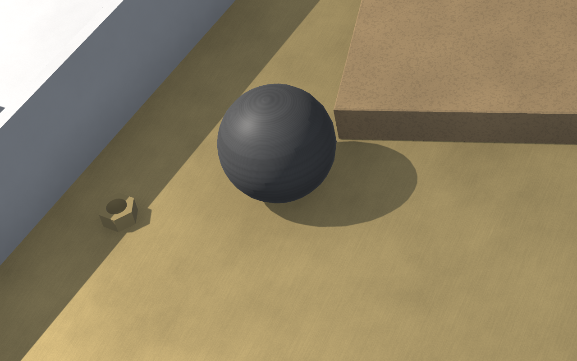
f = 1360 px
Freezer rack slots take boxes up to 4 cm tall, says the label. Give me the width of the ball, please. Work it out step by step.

Distance from the camera ≈ 75.0 cm
Opposite edges: (234, 185), (318, 101)
Span in the image = √((318 − 234)² + (185 − 101)²) = 119 px
Real span = distance from the camera × span in the image / focal length = 75.0 × 119 / 1360 = 6.6 cm
